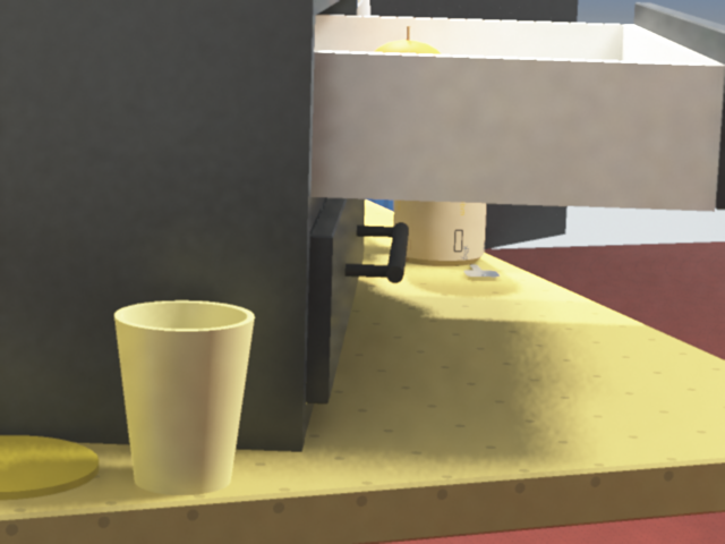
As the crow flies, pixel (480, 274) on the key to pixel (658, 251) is 4927 millimetres.
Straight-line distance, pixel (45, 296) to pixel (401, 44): 406 millimetres.
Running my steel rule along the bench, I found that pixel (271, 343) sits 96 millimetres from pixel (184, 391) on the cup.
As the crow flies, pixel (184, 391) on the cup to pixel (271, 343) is 96 millimetres.
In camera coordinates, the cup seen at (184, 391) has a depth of 860 millimetres.
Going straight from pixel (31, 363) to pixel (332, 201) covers 230 millimetres.
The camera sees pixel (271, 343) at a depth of 946 millimetres.
